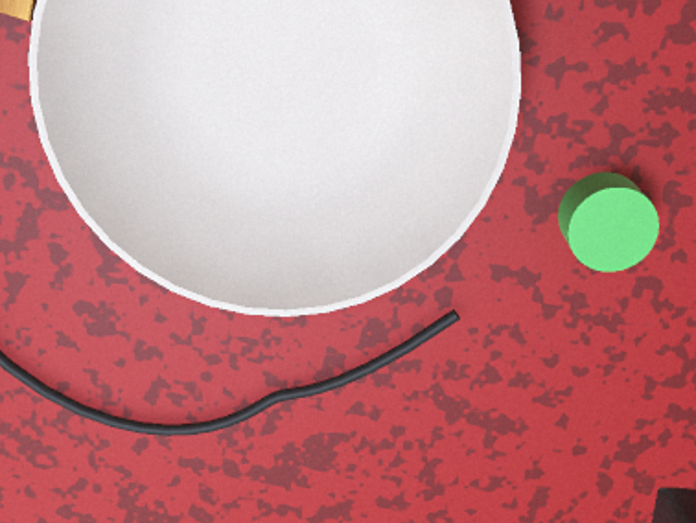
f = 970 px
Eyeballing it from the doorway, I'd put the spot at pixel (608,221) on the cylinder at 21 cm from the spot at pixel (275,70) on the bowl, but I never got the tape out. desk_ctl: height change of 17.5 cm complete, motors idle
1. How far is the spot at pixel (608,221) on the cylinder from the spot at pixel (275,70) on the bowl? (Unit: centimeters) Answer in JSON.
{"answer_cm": 15}
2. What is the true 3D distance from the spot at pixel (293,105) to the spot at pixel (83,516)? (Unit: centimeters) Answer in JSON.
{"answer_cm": 23.7}
